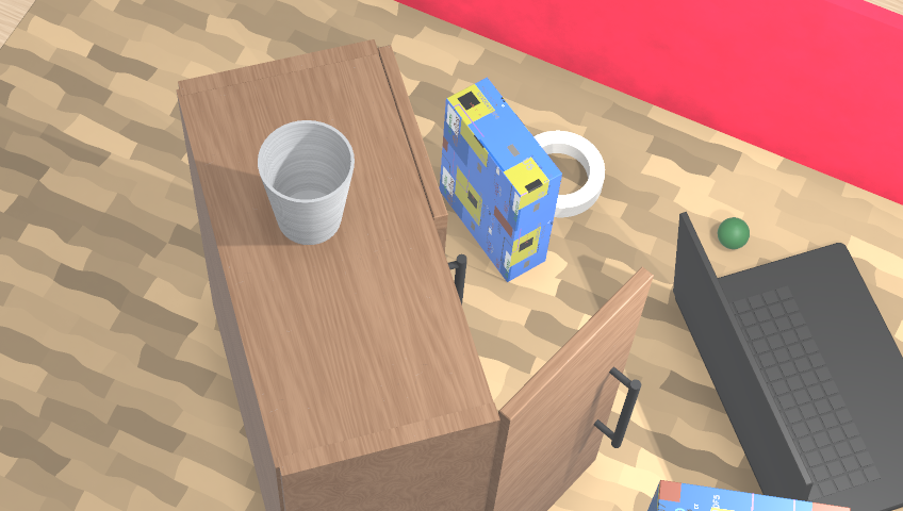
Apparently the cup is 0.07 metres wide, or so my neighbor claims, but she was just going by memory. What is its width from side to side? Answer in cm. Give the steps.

Depth: about 152.9 cm
Edge pixels: (268, 196), (354, 165)
Span in the image = sqrt((354 - 268)^2 + (196 - 165)^2) = 91 px
Focal length: about 1730 px
True span = depth * span in the image / focal length = 152.9 * 91 / 1730 = 8.0 cm
